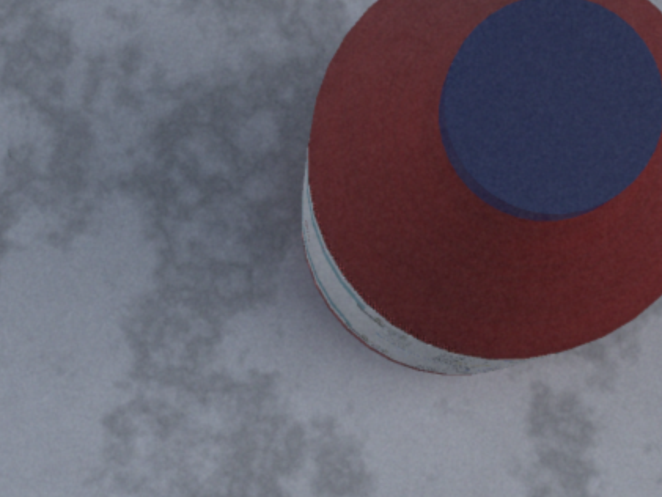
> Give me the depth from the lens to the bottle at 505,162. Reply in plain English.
Looks like 371 mm.
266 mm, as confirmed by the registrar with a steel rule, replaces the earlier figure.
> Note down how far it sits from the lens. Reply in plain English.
266 mm.
